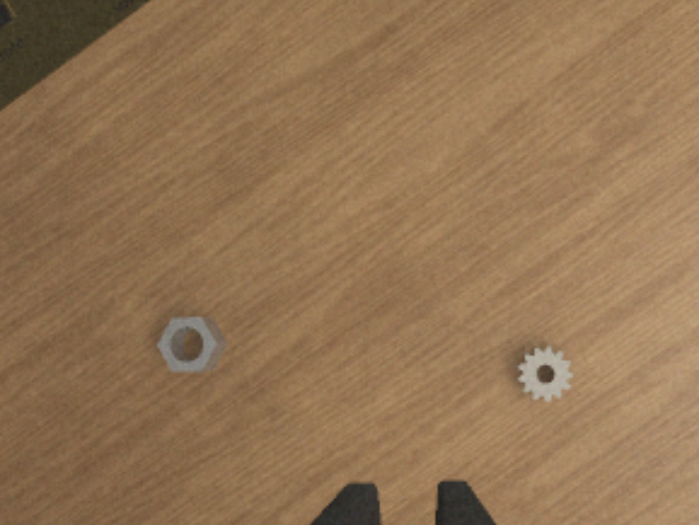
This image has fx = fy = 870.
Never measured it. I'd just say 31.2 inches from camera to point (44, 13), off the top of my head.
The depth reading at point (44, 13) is 54.4 inches.
